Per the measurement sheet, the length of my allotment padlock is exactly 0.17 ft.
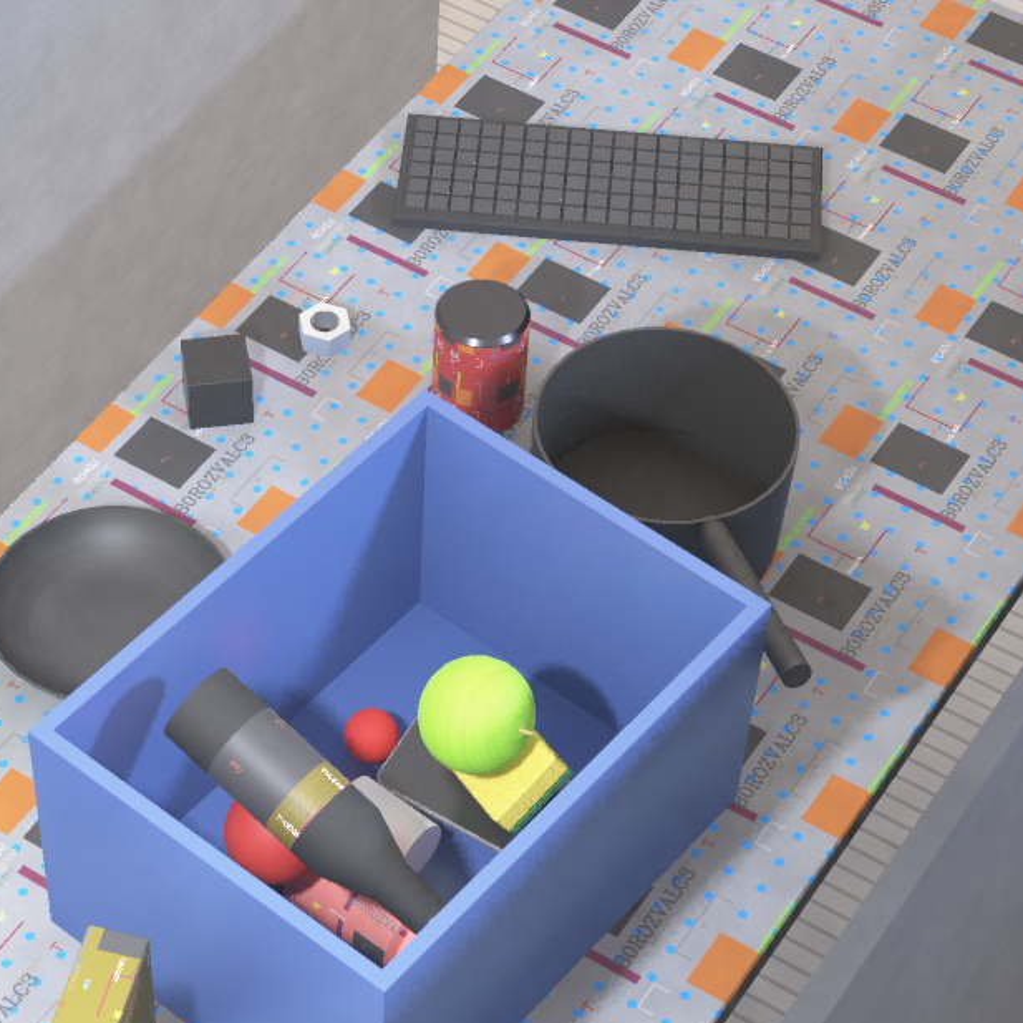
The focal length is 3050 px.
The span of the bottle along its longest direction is 0.7 ft.
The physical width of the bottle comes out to 0.2 ft.
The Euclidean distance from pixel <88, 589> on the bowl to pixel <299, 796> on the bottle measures 1.3 ft.
